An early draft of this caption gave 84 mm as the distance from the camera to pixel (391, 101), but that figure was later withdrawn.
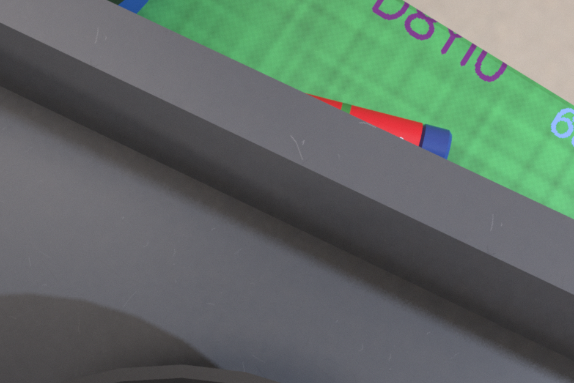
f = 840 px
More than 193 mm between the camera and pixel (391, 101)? yes
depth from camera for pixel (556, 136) 257 mm
